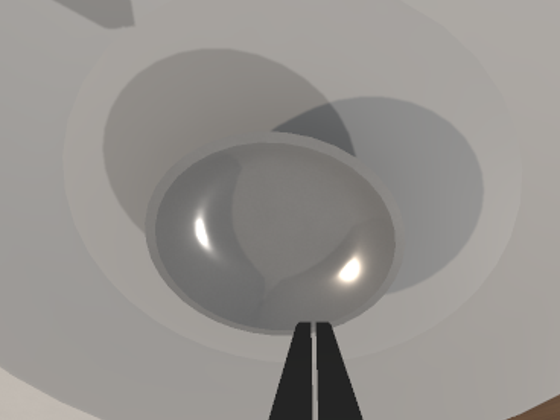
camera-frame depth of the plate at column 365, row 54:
11cm
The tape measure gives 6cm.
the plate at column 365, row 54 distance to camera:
6cm
